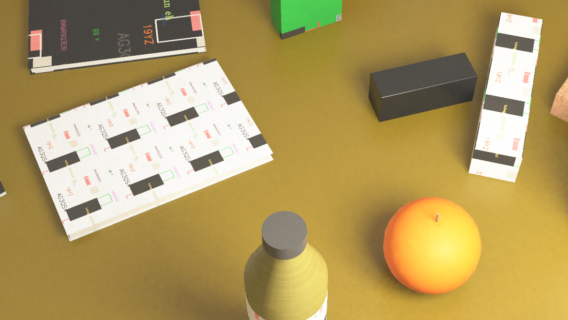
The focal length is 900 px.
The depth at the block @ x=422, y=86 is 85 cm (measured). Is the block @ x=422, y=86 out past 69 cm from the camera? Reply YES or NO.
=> YES
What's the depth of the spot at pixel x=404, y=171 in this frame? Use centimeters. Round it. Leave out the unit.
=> 84
